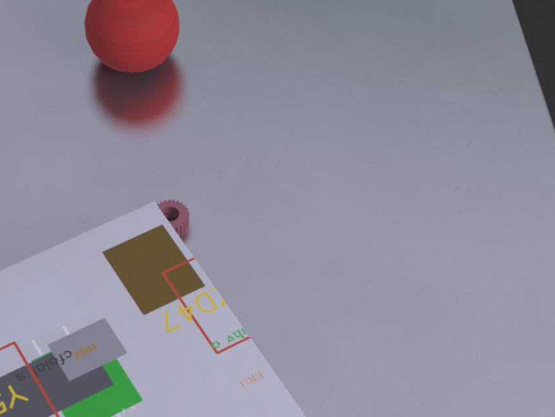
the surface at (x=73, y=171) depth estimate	40.1 inches
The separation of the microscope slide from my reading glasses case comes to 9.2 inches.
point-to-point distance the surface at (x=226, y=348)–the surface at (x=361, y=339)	4.3 inches
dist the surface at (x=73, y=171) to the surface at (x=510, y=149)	11.5 inches
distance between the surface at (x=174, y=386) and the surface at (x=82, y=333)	2.5 inches
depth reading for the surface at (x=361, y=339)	37 inches
